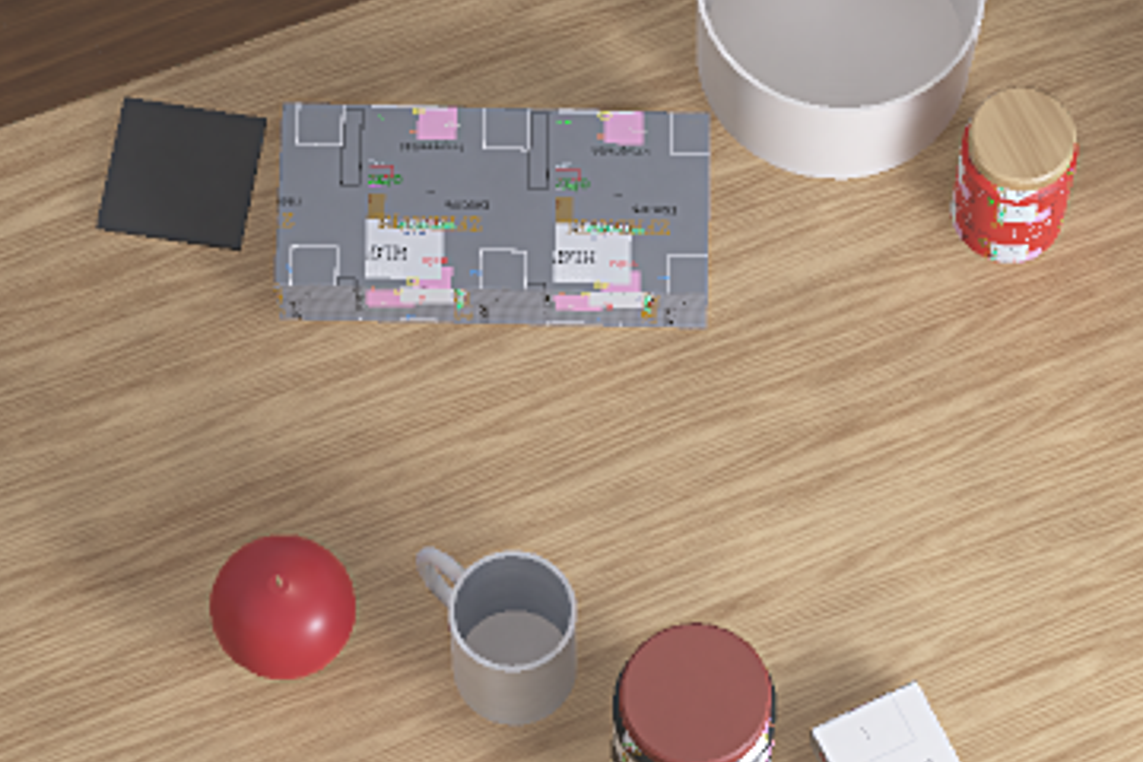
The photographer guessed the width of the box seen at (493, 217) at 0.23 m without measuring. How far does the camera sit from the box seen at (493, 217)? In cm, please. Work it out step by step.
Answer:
Actual size ≈ 12.5 cm
Endpoints: (489, 320), (494, 108)
Apparent size = √((494 - 489)² + (320 - 108)²) = 212 px
Focal length ≈ 4660 px
Depth = focal length · actual size / apparent size = 4660 · 12.5 / 212 = 274.8 cm
